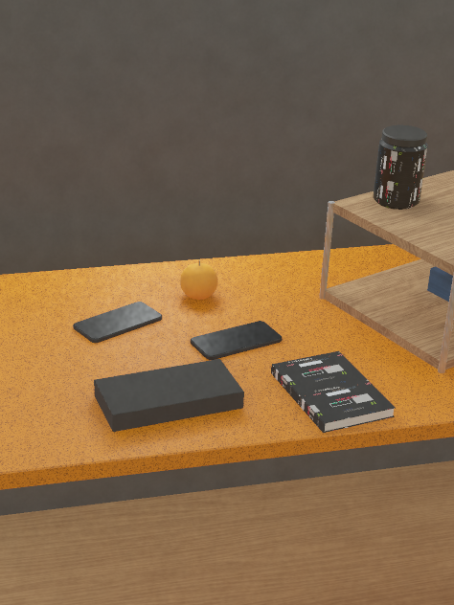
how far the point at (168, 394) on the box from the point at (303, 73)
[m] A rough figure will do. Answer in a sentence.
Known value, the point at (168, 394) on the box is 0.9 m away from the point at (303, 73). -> It's 0.9 m, as stated.
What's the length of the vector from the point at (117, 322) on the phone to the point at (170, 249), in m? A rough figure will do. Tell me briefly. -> Straight line: 0.5 m.
